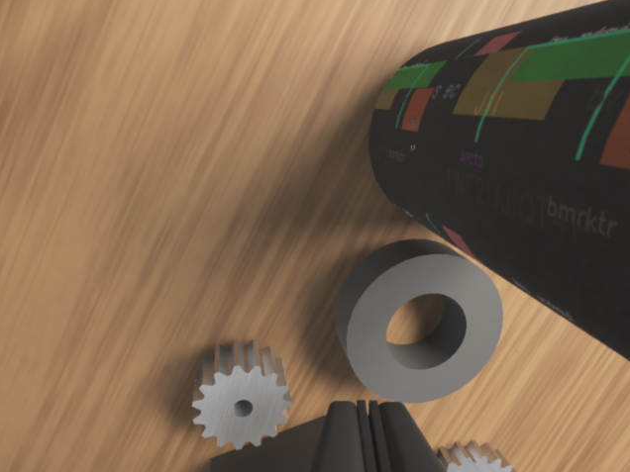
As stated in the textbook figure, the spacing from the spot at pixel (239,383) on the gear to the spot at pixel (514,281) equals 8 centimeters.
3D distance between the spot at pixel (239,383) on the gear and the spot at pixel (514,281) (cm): 8
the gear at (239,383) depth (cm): 12
